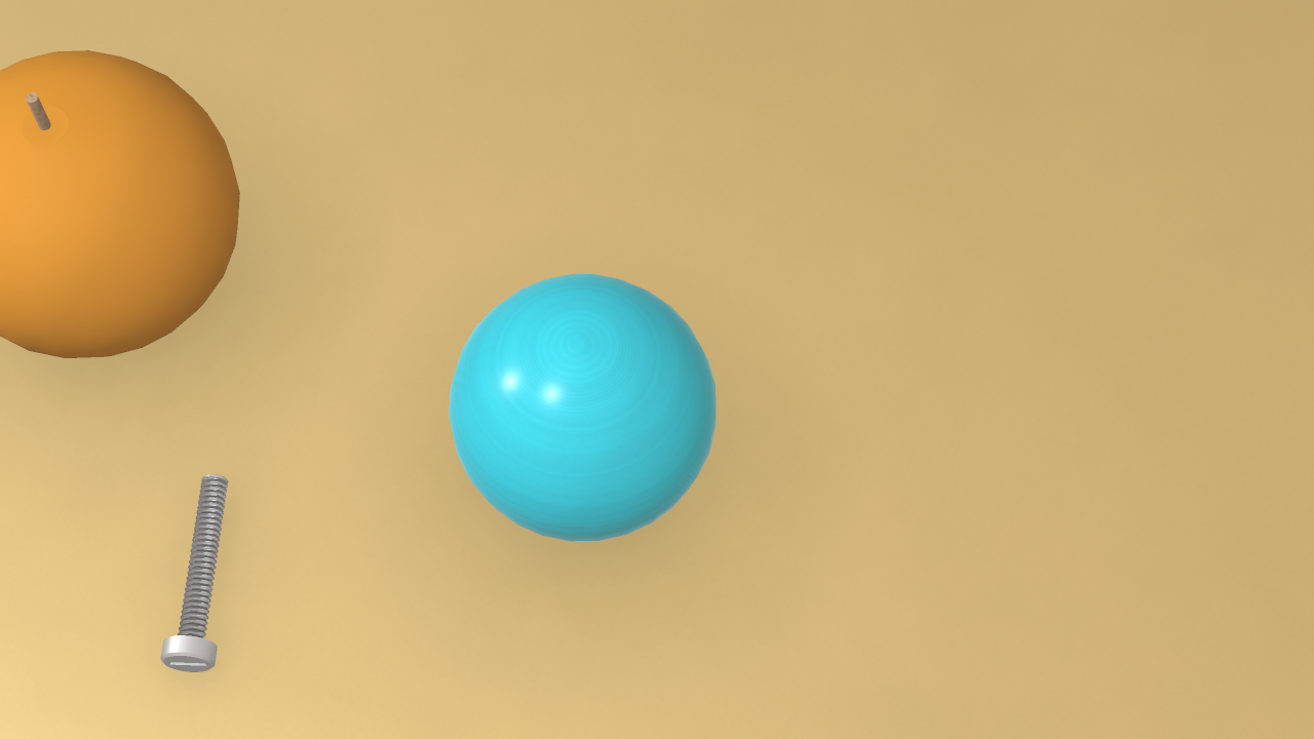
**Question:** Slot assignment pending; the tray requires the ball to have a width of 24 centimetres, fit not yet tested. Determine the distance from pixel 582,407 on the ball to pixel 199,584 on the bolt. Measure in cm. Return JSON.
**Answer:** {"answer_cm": 10}

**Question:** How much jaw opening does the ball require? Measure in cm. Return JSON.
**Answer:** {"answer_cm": 5}

